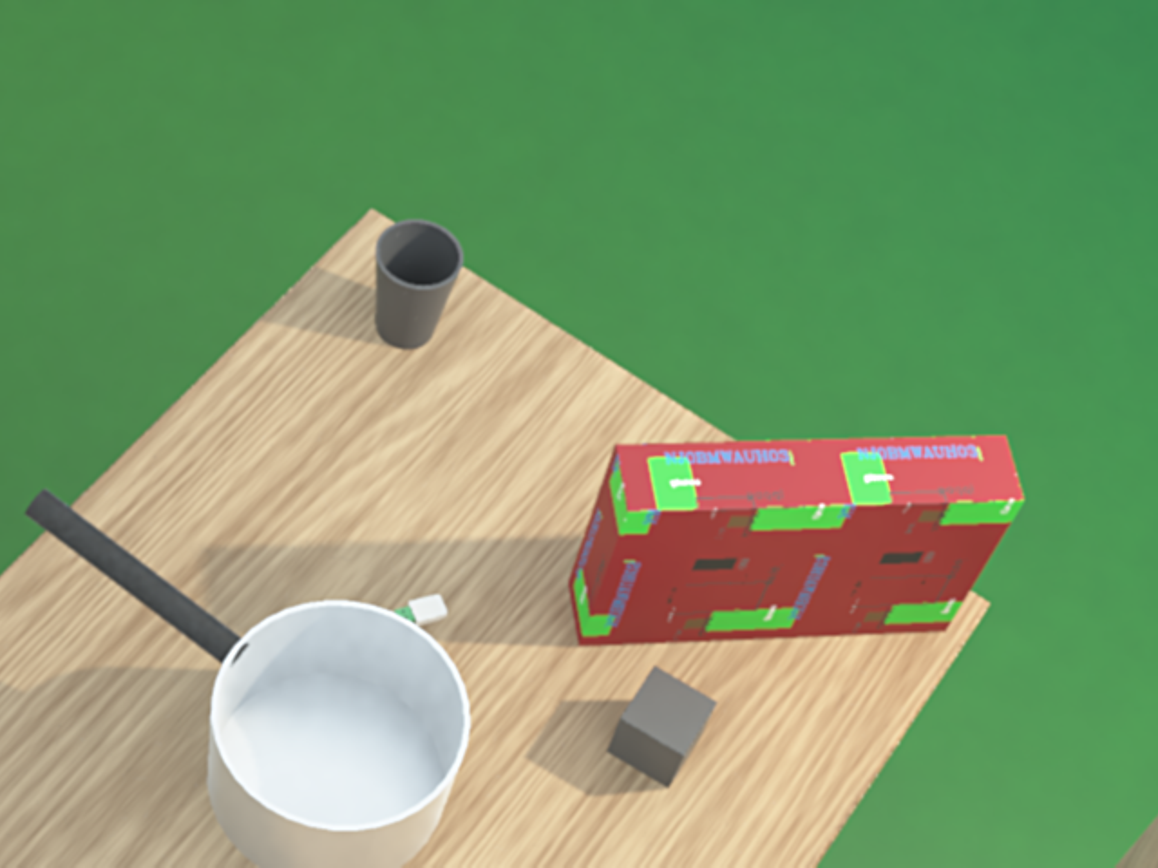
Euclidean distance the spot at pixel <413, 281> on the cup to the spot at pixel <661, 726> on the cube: 0.43 m
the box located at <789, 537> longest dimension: 0.3 m
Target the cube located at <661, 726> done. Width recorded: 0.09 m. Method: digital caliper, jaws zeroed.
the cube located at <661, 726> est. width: 0.09 m
